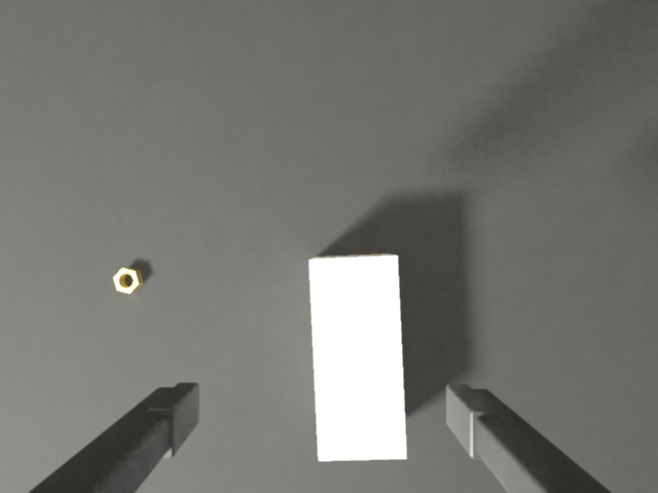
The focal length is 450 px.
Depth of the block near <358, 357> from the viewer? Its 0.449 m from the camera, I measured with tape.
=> 0.449 m.
